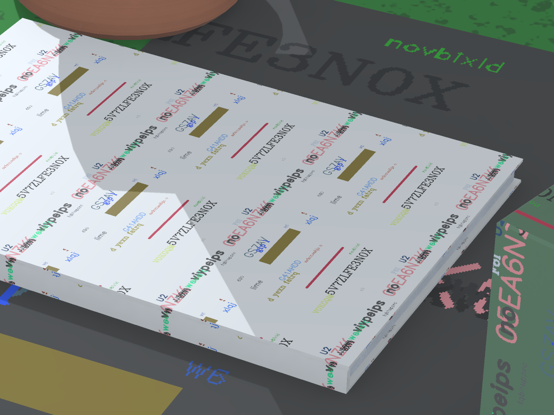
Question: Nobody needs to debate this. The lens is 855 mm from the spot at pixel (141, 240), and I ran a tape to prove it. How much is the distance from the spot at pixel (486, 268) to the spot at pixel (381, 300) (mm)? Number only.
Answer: 53

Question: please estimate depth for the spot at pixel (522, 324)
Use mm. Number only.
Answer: 711

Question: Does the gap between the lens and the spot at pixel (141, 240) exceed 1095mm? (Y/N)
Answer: N

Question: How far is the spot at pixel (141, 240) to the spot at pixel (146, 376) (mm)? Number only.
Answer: 64

